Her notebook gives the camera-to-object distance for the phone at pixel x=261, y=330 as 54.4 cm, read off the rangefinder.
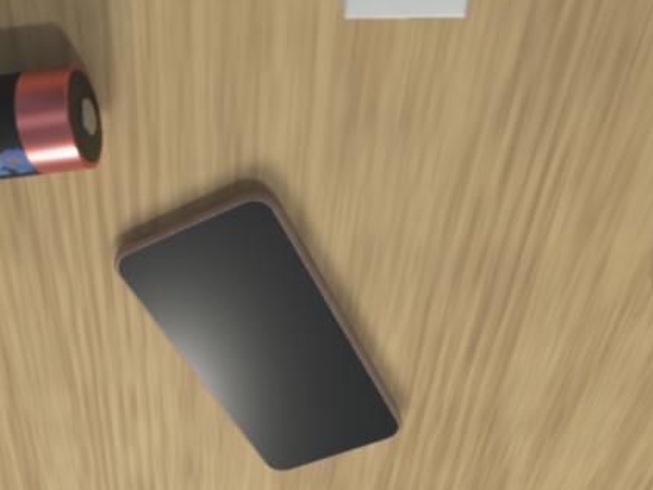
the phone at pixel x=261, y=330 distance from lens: 54.4 cm
